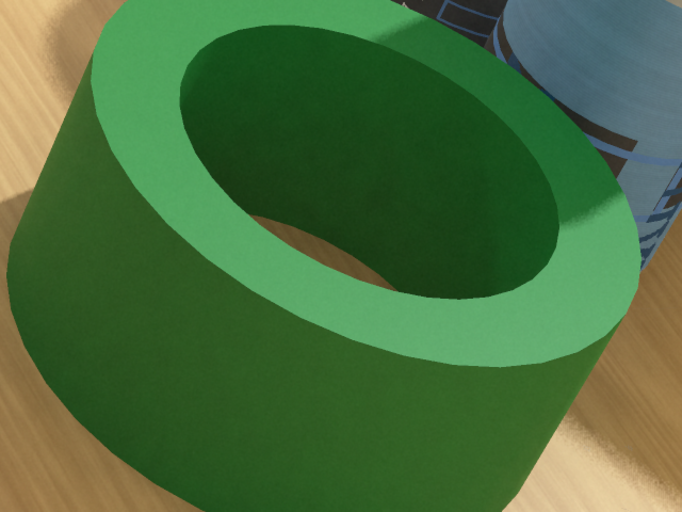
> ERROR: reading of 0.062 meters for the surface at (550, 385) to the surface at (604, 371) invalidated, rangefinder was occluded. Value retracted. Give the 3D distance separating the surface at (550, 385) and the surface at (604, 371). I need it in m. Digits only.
0.082
